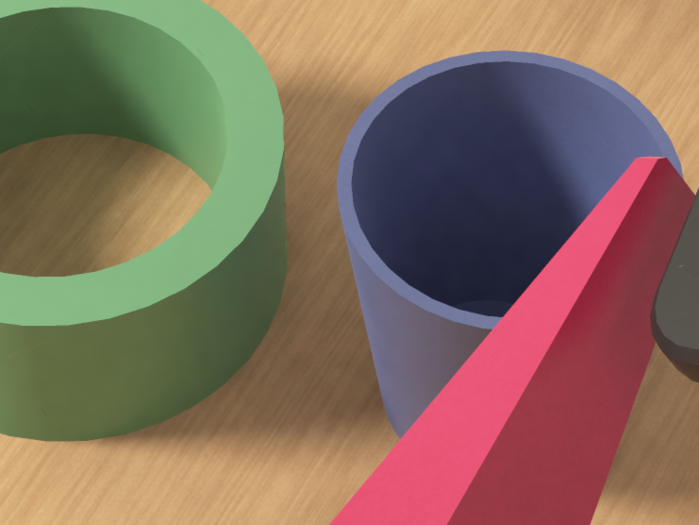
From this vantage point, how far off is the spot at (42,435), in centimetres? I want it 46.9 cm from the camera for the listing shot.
roughly 54 cm
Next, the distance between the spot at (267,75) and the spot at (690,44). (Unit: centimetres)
roughly 12.7 cm
